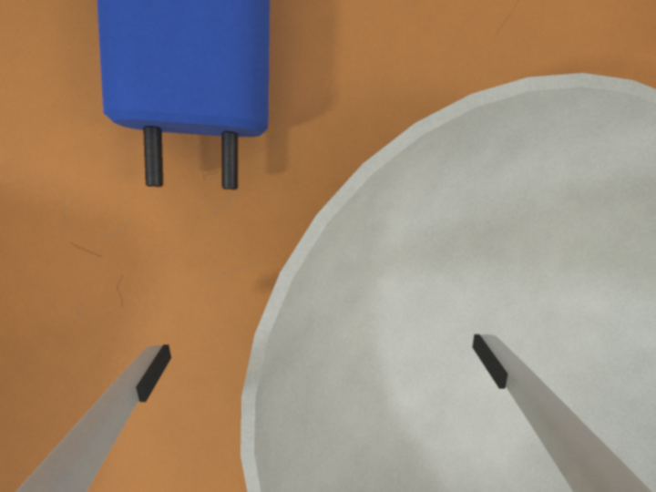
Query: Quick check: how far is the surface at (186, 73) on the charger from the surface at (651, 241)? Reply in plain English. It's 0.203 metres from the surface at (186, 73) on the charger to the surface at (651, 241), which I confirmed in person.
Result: 0.203 metres
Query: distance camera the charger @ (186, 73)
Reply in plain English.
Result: That's 0.109 metres.
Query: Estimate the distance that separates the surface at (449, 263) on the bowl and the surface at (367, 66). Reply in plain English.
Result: It comes to 0.093 metres.
